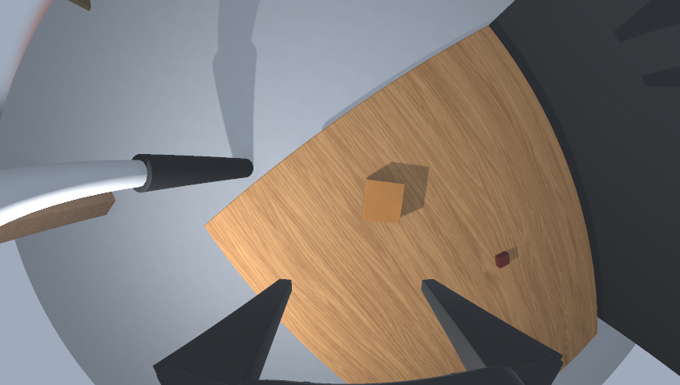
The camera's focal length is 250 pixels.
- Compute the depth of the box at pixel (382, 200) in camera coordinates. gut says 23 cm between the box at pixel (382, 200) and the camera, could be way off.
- The depth of the box at pixel (382, 200) is 42 cm.
